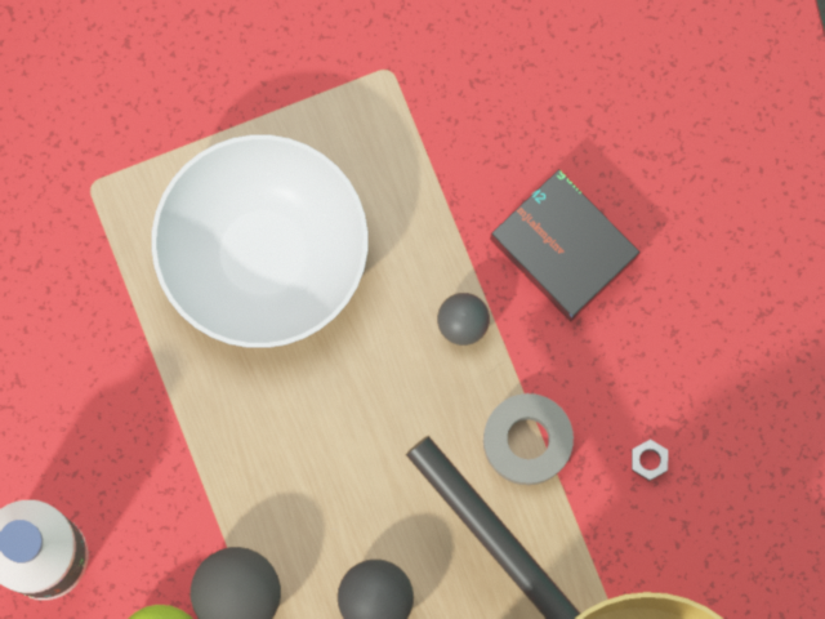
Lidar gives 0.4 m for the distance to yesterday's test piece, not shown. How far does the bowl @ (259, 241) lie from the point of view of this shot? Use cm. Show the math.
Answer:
True size ~ 15.8 cm
Edges: (152, 241), (366, 241)
Size in pixels = 366 - 152 = 214 px
Focal length ~ 2880 px
Depth = focal length * true size / size in pixels = 2880 * 15.8 / 214 = 212.6 cm
